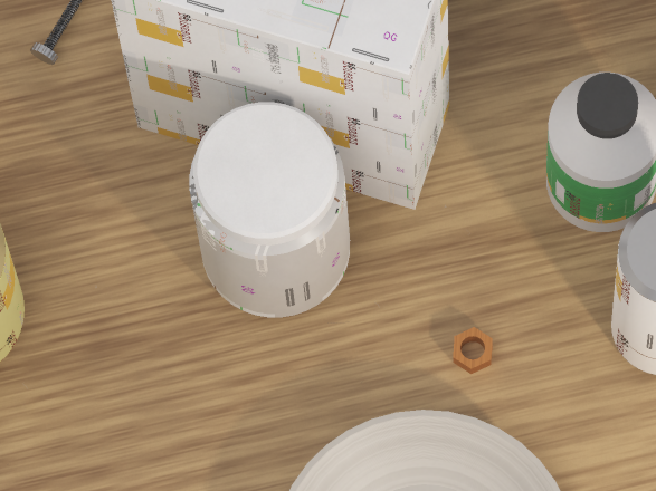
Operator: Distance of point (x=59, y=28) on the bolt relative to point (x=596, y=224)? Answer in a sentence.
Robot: A straight line from point (x=59, y=28) on the bolt to point (x=596, y=224) would be 1 ft long.
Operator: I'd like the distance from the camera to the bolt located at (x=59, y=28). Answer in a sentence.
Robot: In camera coordinates, the bolt located at (x=59, y=28) has a depth of 8 ft.
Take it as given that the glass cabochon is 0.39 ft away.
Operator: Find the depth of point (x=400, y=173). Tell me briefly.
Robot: The camera sees point (x=400, y=173) at a depth of 8 ft.
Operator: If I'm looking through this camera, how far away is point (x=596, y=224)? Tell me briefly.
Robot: The distance between the lens and point (x=596, y=224) is 8 ft.
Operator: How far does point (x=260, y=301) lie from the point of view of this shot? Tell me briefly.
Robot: In camera coordinates, point (x=260, y=301) has a depth of 8 ft.
